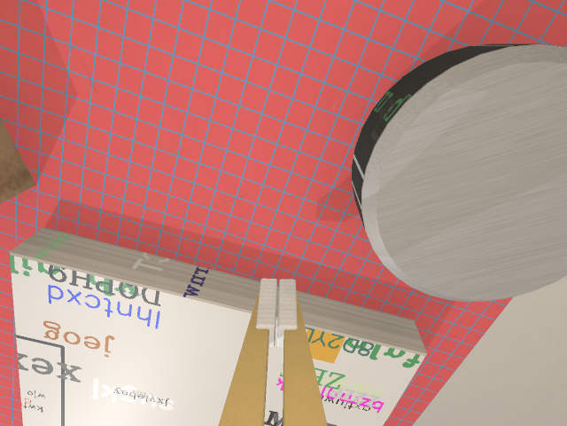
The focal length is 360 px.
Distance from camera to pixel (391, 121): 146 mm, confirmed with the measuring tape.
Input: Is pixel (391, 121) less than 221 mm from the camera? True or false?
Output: true
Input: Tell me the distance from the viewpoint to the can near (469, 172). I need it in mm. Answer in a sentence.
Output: The depth is 148 mm.
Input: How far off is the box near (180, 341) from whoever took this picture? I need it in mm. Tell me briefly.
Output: 219 mm.
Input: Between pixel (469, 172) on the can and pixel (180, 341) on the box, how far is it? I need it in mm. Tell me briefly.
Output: 183 mm
